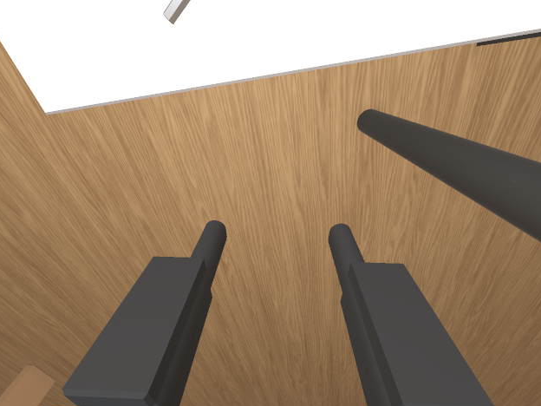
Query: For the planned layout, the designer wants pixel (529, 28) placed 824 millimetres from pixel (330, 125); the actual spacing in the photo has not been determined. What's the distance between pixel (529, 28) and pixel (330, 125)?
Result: about 738 millimetres
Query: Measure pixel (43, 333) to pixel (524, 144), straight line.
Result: about 3074 millimetres
